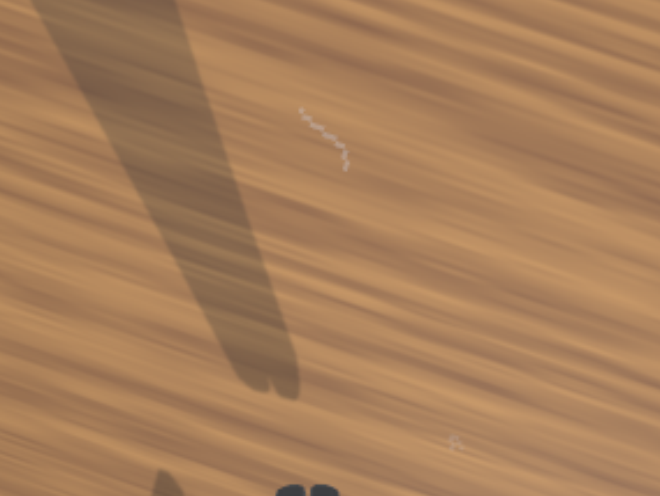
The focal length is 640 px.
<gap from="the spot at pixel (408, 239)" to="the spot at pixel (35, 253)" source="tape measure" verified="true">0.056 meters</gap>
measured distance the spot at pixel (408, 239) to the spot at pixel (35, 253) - 0.056 meters
